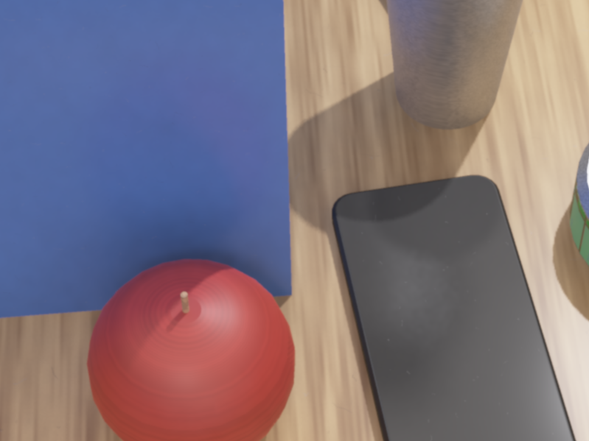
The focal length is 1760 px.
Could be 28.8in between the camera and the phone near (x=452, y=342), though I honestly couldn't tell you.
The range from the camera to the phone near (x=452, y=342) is 27.9in.
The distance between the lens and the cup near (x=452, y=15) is 28in.
